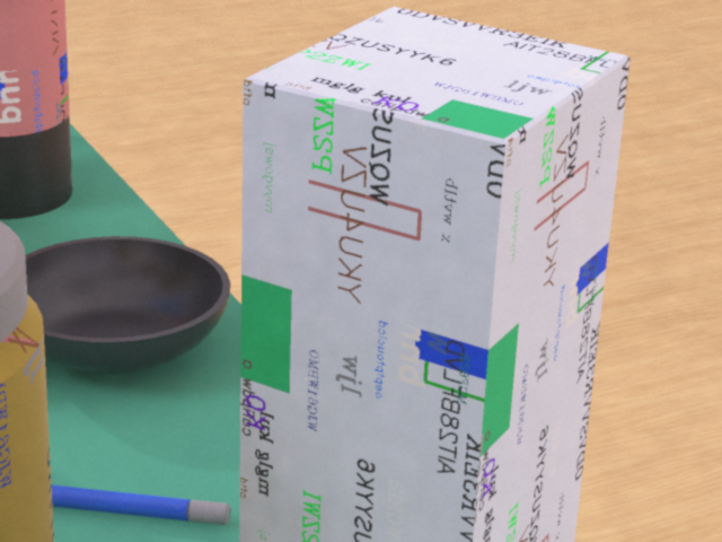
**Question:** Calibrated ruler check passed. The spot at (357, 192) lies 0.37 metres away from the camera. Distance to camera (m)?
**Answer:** 0.37 metres

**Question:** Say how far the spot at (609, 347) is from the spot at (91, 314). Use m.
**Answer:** Around 1.77 metres

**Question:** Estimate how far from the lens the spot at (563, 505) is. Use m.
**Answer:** Around 0.44 metres

